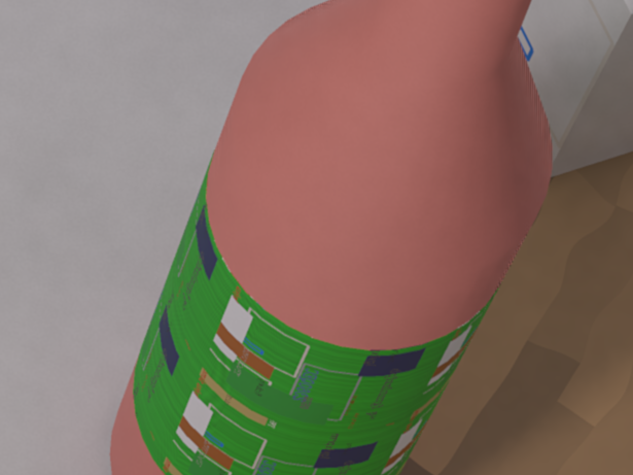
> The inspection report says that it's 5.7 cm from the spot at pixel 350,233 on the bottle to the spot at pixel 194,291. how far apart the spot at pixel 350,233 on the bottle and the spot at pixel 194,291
5.7 cm.
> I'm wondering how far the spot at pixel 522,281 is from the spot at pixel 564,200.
2.2 cm.
